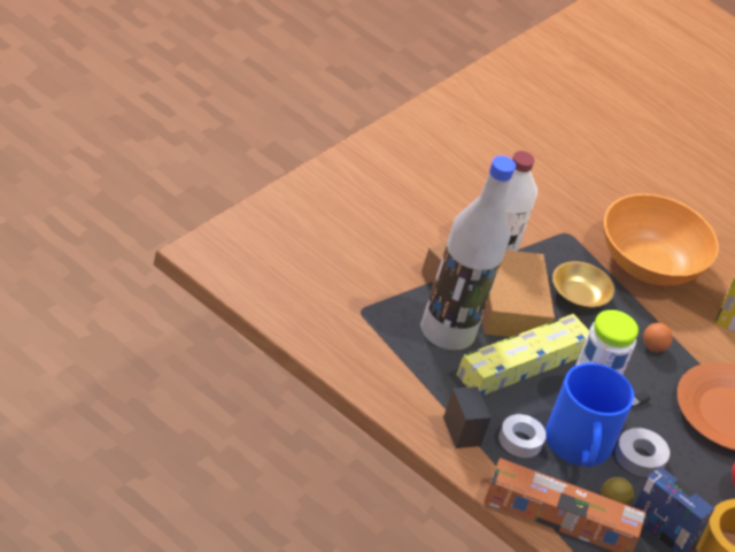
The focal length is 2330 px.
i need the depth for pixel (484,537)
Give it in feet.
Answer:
13.6
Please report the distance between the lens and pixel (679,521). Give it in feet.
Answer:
9.6
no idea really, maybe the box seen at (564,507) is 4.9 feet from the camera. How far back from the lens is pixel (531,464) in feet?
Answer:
9.9
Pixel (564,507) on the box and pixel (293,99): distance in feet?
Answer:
7.1
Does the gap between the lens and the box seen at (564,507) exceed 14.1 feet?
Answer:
no
